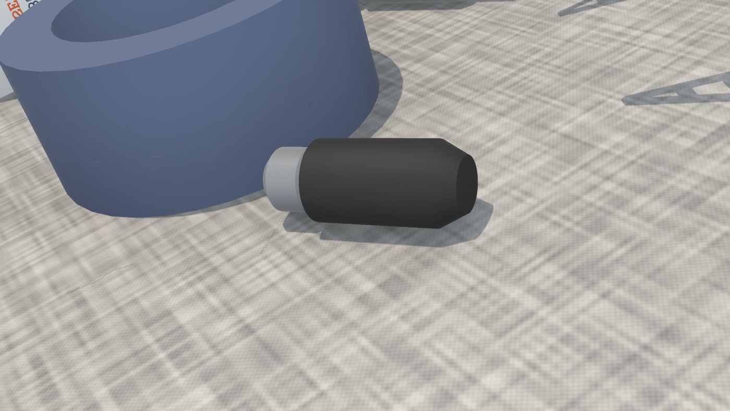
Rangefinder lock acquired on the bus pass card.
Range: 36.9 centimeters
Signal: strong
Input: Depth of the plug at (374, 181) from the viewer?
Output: Its depth is about 20.5 centimeters.
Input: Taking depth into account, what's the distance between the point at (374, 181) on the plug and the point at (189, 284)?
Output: Roughly 5.5 centimeters in a straight line.
